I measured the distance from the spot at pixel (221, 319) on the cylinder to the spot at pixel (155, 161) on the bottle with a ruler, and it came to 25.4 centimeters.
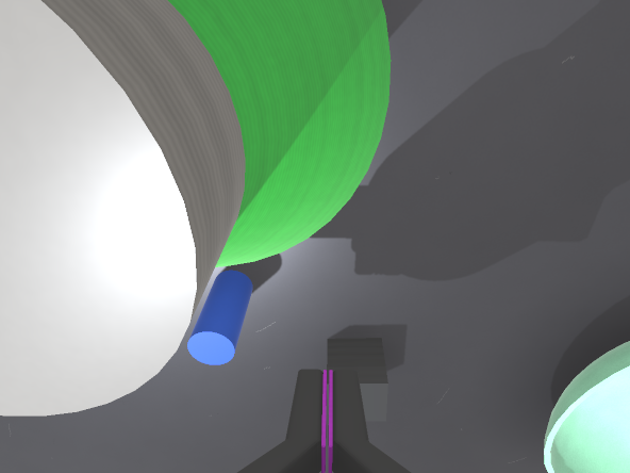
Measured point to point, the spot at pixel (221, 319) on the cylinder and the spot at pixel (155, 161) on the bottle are 25.4 centimeters apart.
